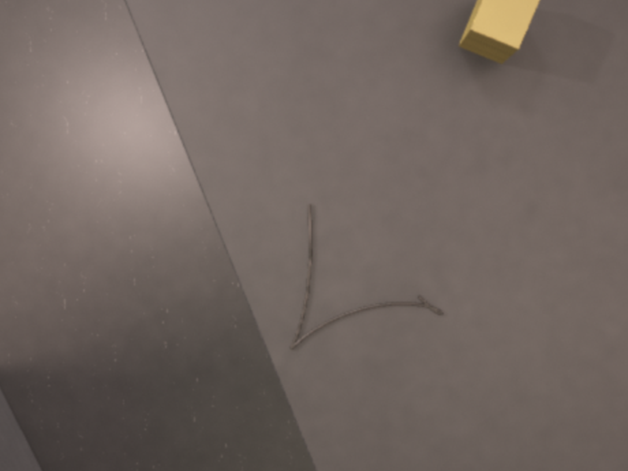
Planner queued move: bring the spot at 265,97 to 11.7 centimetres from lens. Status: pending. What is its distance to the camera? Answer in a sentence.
The distance from the camera to the spot at 265,97 is 39.4 centimetres.
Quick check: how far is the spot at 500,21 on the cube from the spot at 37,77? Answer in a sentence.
The straight-line distance between the spot at 500,21 on the cube and the spot at 37,77 is 109.1 centimetres.
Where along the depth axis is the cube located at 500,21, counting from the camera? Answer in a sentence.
The z-distance from the camera to the cube located at 500,21 is 33.7 centimetres.
